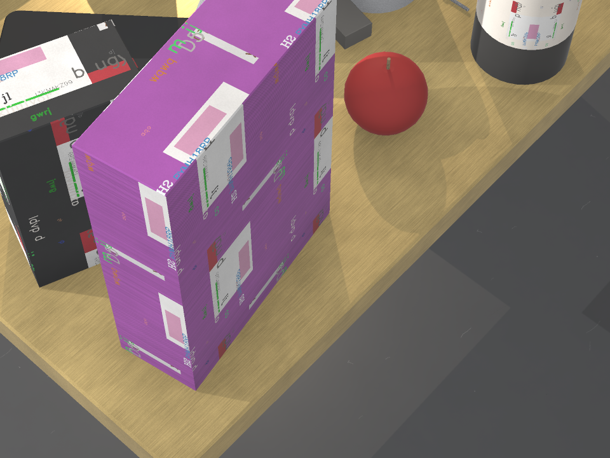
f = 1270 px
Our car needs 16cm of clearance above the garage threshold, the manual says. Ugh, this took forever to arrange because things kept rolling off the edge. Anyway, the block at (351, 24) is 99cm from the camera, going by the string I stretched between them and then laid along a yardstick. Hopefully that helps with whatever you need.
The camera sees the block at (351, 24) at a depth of 99cm.
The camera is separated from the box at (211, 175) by 69cm.
